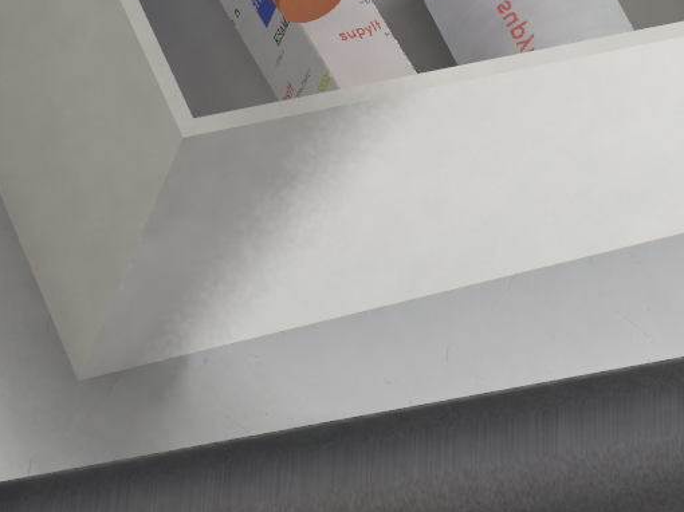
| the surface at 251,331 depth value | 40 inches |
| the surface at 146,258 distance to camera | 36 inches |
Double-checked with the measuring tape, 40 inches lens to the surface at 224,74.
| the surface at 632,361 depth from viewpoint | 40 inches |
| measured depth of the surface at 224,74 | 40 inches |
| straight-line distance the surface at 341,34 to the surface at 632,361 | 7 inches |
